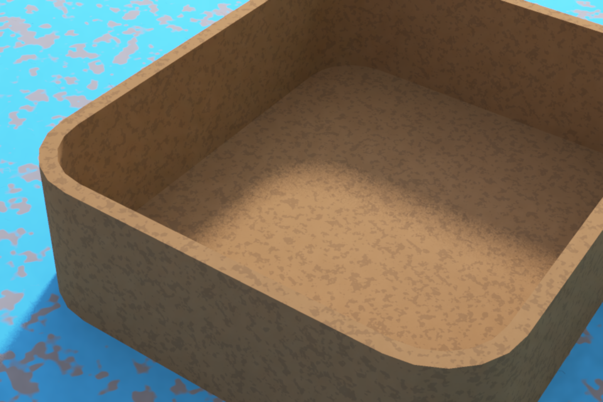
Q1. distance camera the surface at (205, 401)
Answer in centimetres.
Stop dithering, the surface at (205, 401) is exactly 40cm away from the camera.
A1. 40cm

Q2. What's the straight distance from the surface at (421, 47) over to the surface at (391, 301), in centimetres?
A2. about 17.5cm

